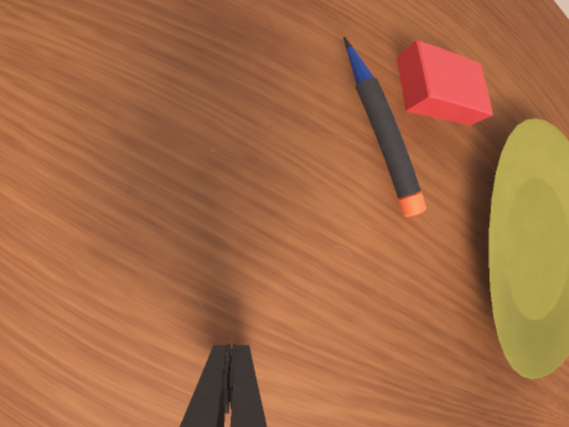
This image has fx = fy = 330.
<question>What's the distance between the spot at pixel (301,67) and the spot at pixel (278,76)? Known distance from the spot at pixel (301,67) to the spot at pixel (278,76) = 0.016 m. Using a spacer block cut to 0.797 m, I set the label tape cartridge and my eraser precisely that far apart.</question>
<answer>0.016 m</answer>
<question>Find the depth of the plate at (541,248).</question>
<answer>Around 0.214 m</answer>
